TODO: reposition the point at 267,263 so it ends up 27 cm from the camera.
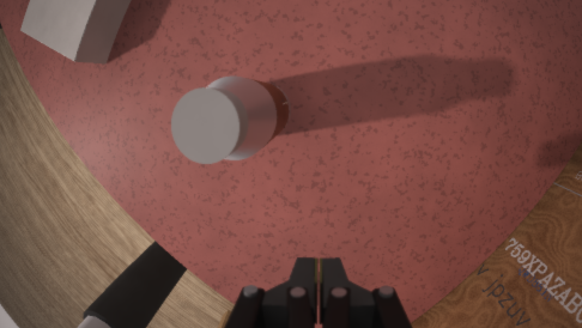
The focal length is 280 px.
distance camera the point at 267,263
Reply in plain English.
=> Close to 25 cm.
